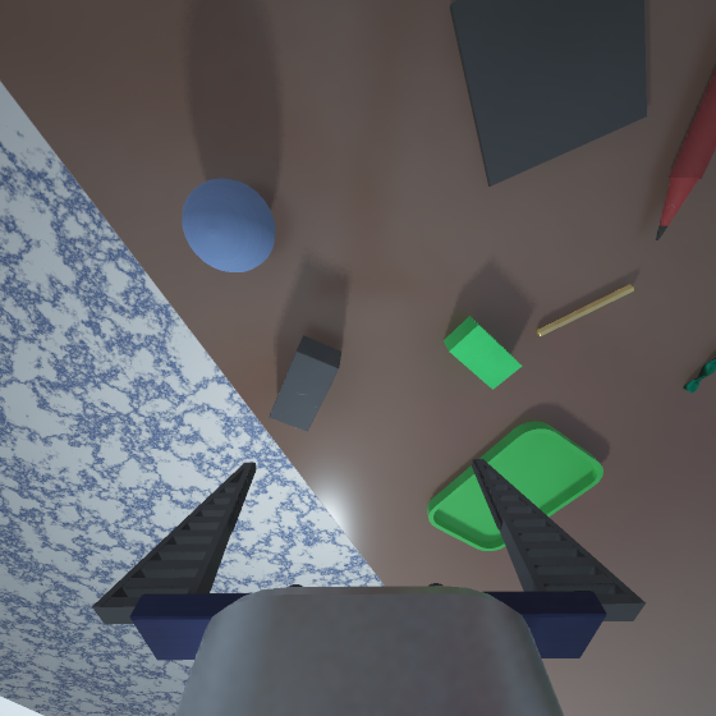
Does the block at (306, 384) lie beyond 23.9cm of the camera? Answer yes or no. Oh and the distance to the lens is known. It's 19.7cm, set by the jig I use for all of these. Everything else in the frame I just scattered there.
no
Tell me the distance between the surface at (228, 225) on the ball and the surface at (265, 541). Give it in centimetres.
149
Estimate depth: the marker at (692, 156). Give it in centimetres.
15.3
